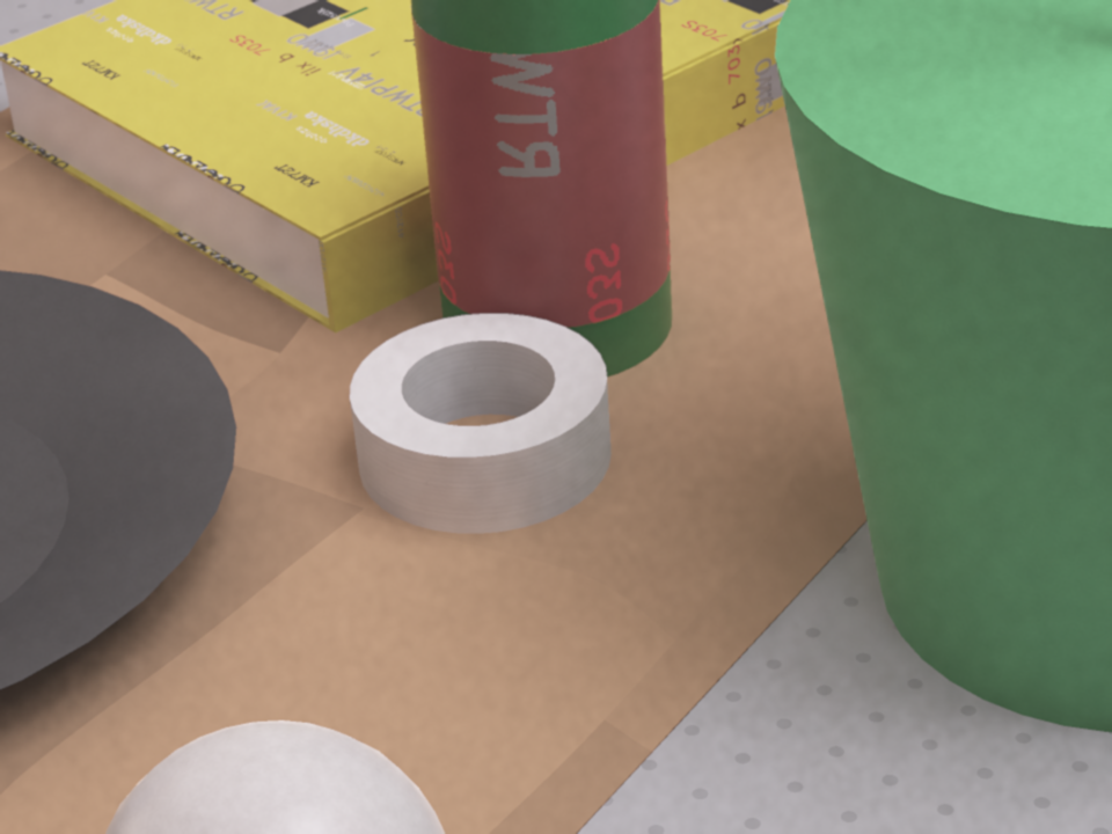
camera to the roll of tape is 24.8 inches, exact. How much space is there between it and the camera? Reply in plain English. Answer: The camera is separated from the roll of tape by 24.8 inches.
